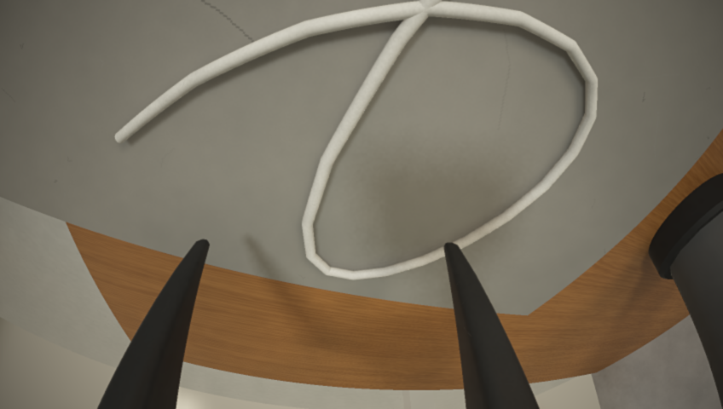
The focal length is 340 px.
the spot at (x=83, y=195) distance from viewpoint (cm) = 12.2
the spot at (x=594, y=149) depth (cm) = 11.2
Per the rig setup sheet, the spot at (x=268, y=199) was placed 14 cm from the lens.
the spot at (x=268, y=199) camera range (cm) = 14
